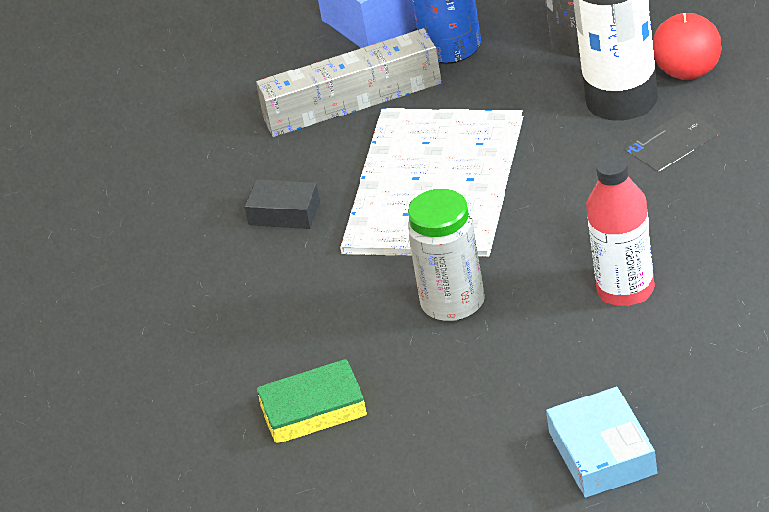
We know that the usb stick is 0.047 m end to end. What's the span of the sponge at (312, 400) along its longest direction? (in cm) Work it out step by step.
Distance from the camera ~ 302.6 cm
Opposite edges: (264, 416), (358, 386)
Size in the image = sqrt((358 - 264)**2 + (416 - 386)**2) = 99 px
Focal length ~ 3210 px
Actual size = distance from the camera * size in the image / focal length = 302.6 * 99 / 3210 = 9.3 cm
